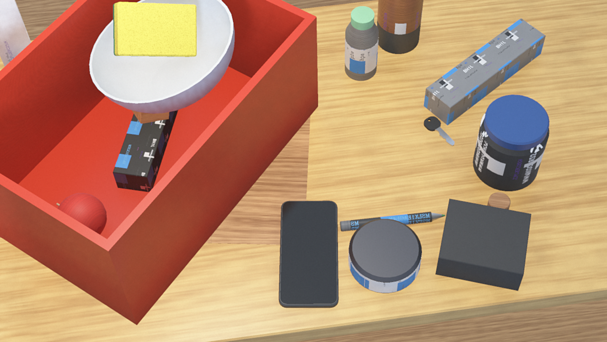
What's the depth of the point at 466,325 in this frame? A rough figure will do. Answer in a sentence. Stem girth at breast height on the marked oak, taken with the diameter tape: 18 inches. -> Relative to the camera, the point at 466,325 sits at a depth of 82 inches.
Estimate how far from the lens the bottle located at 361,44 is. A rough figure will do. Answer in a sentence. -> The bottle located at 361,44 has a depth from the camera of 48 inches.
